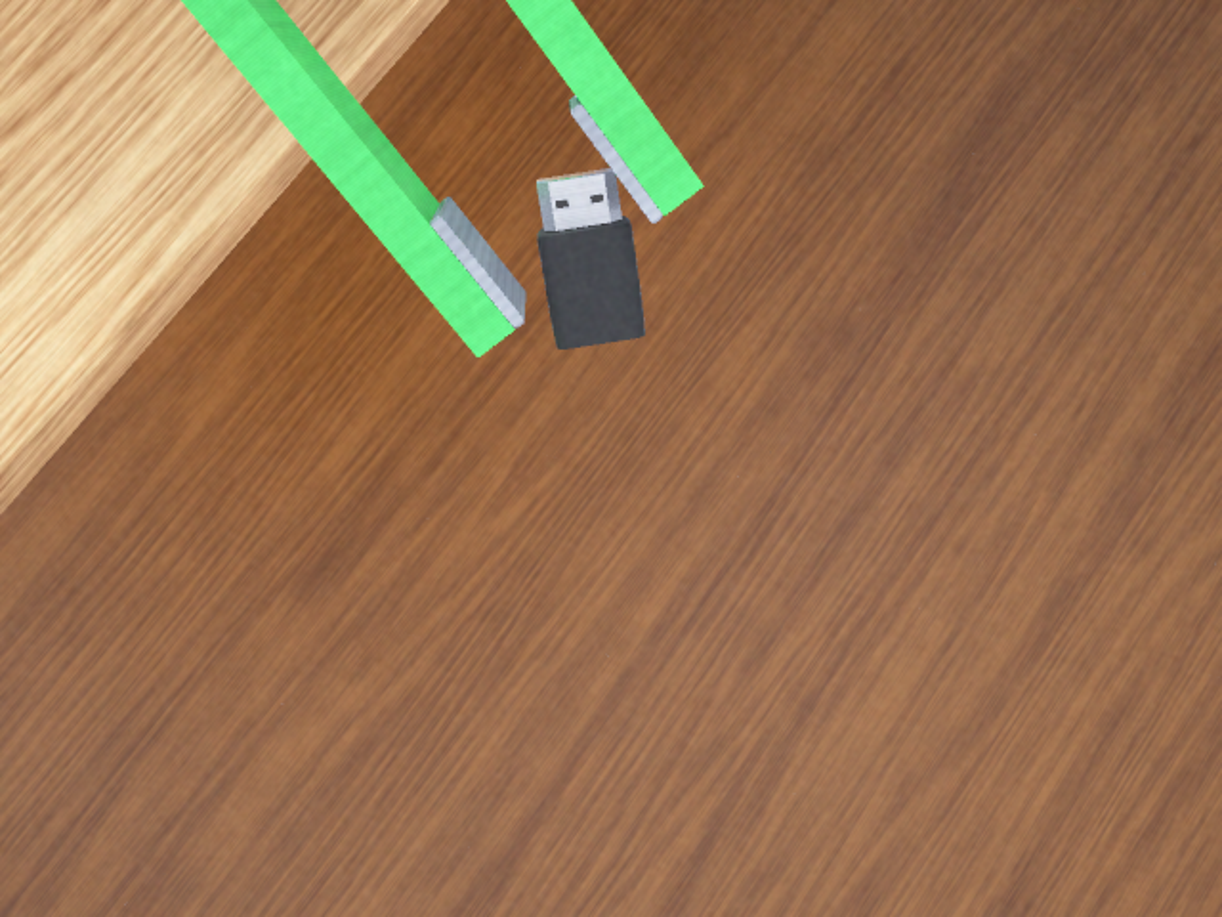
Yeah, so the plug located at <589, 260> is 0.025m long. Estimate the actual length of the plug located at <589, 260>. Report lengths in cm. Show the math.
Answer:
True span ≈ 2.5 cm (as stated)
No estimate is needed, so the answer is 2.5 cm.
